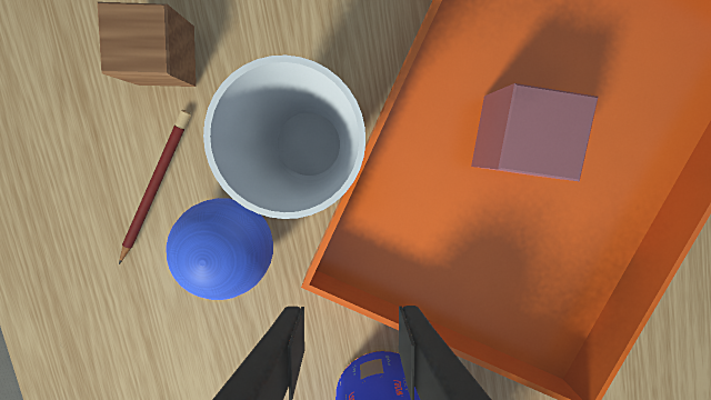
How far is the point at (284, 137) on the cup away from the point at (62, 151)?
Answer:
Straight line: 16.3 centimetres.
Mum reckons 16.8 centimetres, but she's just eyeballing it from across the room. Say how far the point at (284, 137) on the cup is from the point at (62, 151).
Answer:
About 16.3 centimetres apart.
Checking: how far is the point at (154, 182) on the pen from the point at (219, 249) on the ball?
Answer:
Somewhere around 9.3 centimetres.
